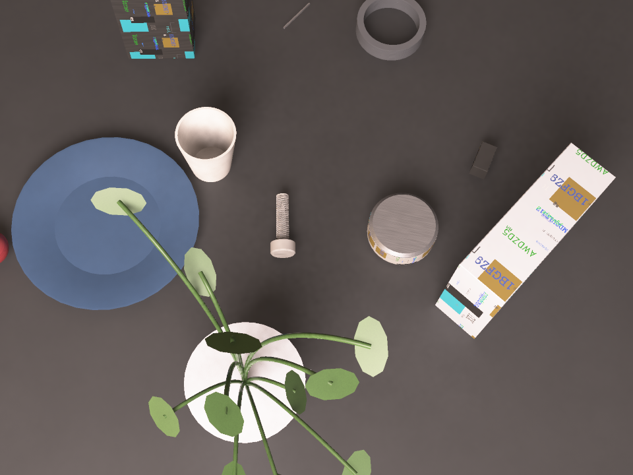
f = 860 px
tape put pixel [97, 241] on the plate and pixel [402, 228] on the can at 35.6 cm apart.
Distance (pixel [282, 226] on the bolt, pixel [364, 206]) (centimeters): 10.6
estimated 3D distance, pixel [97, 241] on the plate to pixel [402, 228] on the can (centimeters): 35.6
